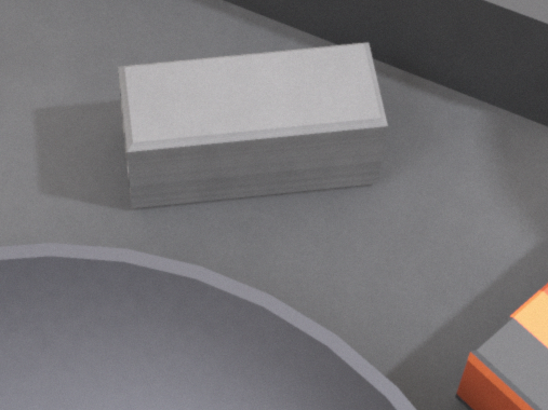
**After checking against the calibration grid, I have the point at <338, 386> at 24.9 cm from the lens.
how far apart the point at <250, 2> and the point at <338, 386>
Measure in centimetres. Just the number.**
10.2

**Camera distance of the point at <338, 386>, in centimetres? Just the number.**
24.9

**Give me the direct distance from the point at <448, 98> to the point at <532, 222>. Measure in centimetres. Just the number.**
3.3

